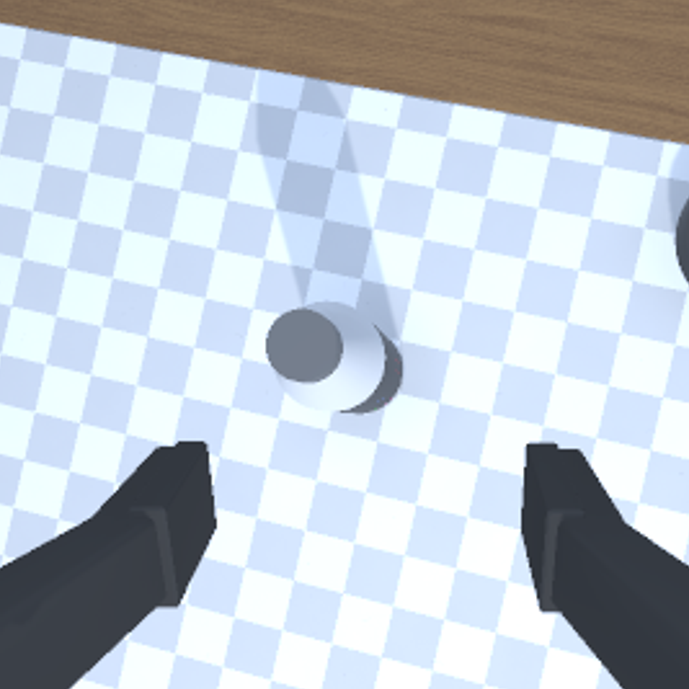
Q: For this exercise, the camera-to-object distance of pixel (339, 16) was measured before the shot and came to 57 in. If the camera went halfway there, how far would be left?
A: 28.5 in
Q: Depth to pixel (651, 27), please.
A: about 52.7 in
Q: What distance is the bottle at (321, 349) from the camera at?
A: about 11.9 in
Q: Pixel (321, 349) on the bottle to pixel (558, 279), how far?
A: about 8.1 in
